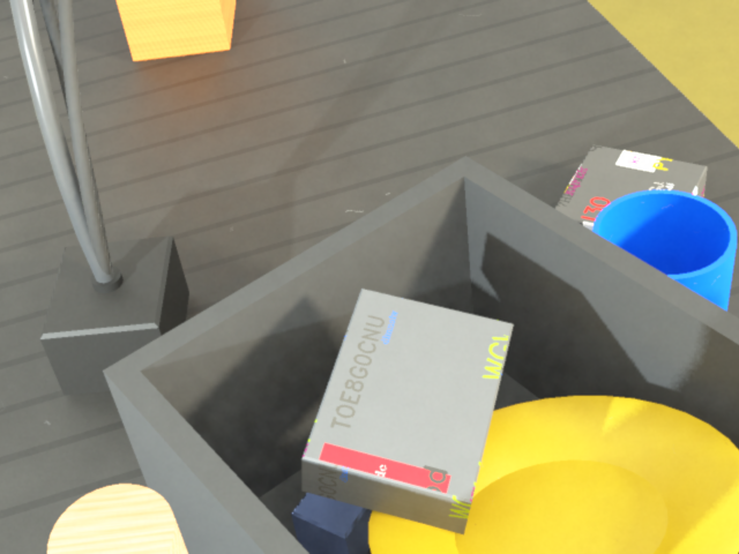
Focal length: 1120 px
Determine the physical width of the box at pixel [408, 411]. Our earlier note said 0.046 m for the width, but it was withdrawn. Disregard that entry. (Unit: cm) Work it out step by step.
Distance from the camera ≈ 43.7 cm
Edge pixels: (325, 390), (487, 429)
Size in the image = √((487 − 325)² + (429 − 390)²) = 167 px
Physical size = distance from the camera × size in the image / focal length = 43.7 × 167 / 1120 = 6.5 cm
